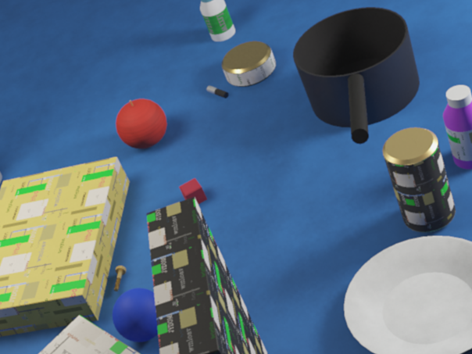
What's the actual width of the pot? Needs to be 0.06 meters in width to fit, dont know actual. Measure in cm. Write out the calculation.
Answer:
Distance ≈ 144.4 cm
Edges: (307, 94), (412, 54)
Size in the image = √((412 − 307)² + (94 − 54)²) = 112 px
Focal length ≈ 1010 px
Actual size = distance × size in the image / focal length = 144.4 × 112 / 1010 = 16.0 cm
